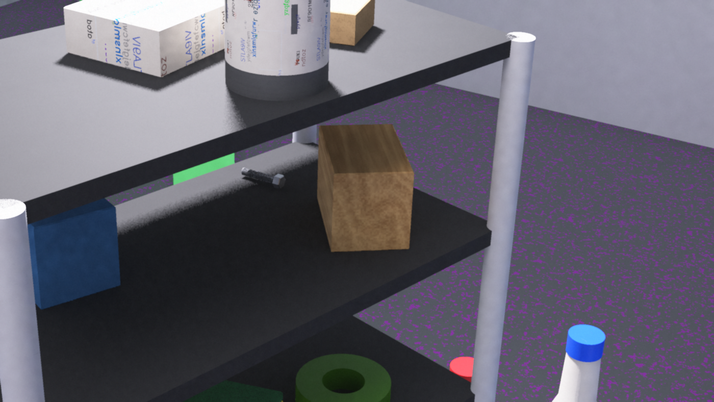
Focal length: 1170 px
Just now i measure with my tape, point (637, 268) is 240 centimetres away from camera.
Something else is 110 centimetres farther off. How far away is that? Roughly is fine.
350 centimetres
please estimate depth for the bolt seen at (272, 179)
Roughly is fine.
67 centimetres
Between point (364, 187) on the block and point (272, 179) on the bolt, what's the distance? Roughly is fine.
10 centimetres
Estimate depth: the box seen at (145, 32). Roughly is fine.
52 centimetres
